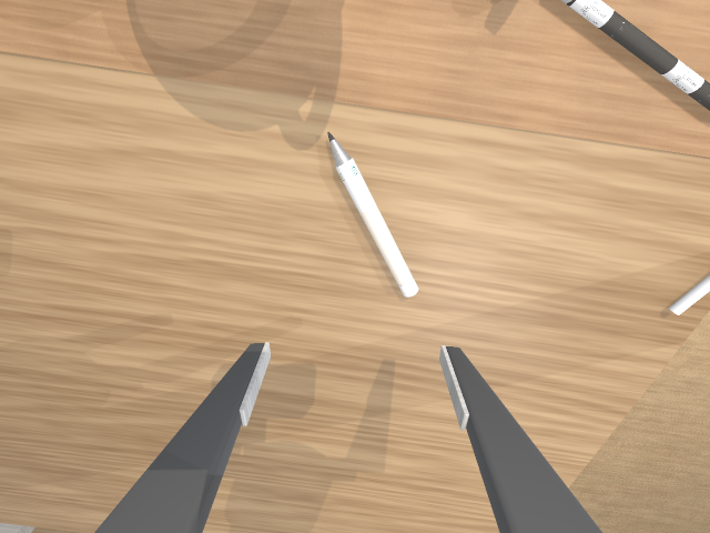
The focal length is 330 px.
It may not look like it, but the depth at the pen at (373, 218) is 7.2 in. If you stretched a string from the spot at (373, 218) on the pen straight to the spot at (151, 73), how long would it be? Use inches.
Approx. 5.2 in
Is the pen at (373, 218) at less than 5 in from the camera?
No
